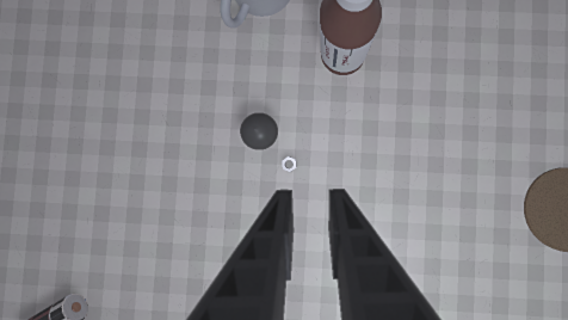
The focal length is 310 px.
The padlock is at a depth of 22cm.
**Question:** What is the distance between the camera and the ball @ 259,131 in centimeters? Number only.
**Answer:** 34

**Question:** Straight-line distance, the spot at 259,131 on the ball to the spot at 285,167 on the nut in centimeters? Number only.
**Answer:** 5.7

